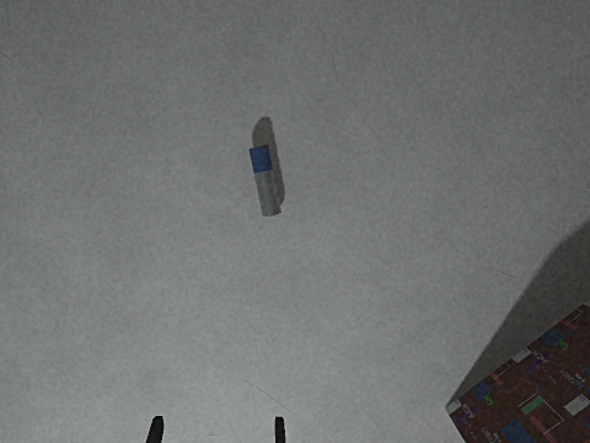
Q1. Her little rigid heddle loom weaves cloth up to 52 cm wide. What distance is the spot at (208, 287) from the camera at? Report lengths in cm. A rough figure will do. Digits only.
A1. 34

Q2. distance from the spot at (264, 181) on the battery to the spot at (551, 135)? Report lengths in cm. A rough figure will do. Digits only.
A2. 20

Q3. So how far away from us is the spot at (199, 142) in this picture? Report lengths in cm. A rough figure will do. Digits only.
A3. 32

